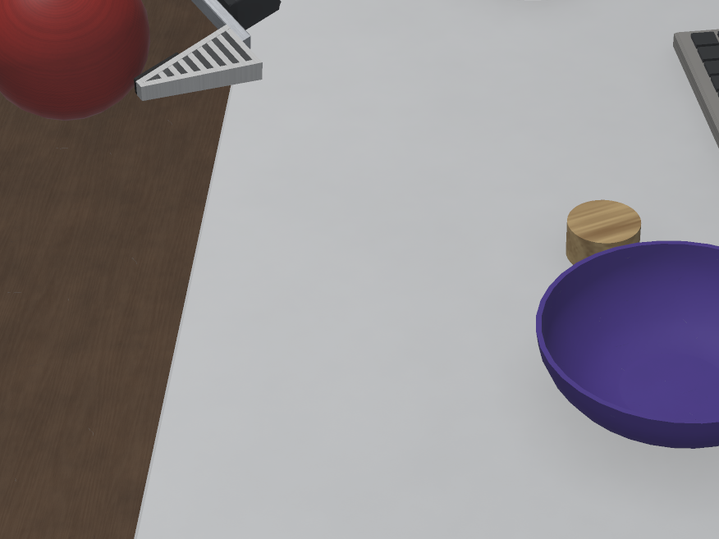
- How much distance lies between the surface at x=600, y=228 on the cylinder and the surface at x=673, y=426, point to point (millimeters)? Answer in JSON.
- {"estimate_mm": 202}
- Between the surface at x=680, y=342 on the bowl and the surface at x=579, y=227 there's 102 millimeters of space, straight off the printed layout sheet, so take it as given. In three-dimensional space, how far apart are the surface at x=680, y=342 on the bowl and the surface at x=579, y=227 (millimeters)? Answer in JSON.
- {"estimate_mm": 102}
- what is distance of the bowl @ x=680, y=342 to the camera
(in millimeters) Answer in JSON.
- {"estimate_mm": 1075}
